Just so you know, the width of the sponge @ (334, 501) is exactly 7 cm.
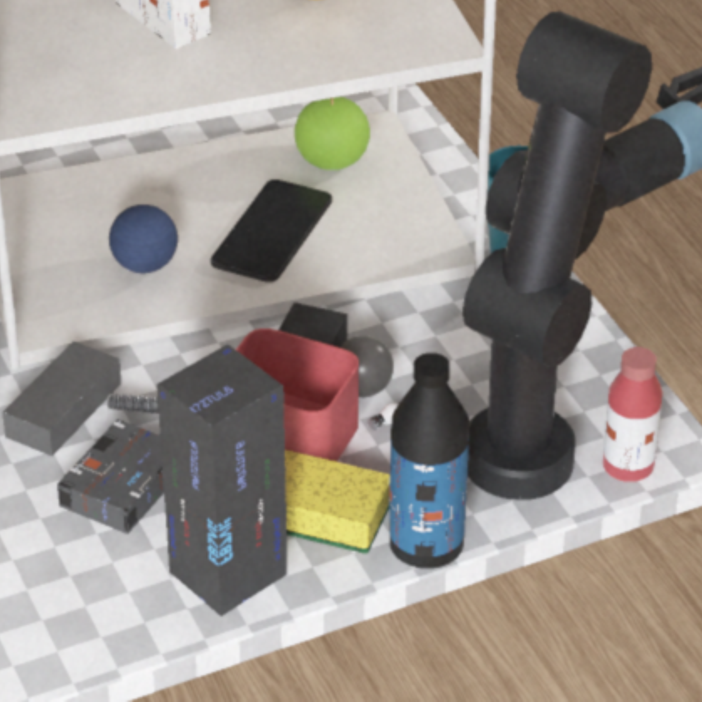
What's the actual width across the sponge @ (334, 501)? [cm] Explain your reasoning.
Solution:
True size = 7.0 cm, as given
No estimate is needed, so the answer is 7.0 cm.
